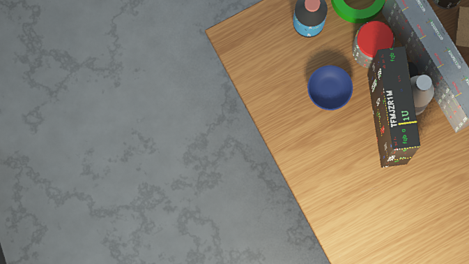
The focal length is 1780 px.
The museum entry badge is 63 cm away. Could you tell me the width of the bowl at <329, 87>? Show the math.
Distance from the camera ≈ 366.0 cm
Edges: (314, 71), (346, 104)
Span in pixels = √((346 − 314)² + (104 − 71)²) = 46 px
True span = distance from the camera × span in pixels / focal length = 366.0 × 46 / 1780 = 9.5 cm
